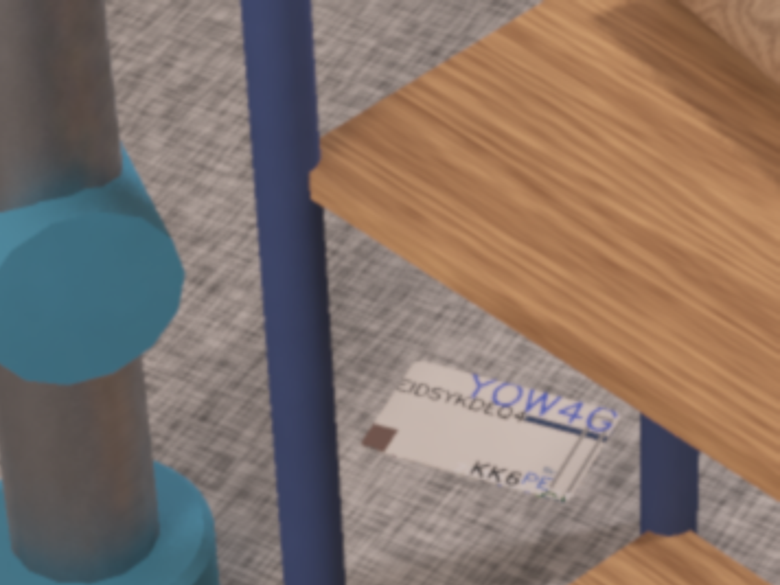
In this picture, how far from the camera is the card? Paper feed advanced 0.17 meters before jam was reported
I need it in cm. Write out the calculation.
Real span ≈ 8.4 cm
Edges: (389, 402), (594, 458)
Span in the image = √((594 - 389)² + (458 - 402)²) = 213 px
Focal length ≈ 4160 px
Depth = focal length × real span / span in the image = 4160 × 8.4 / 213 = 164.1 cm
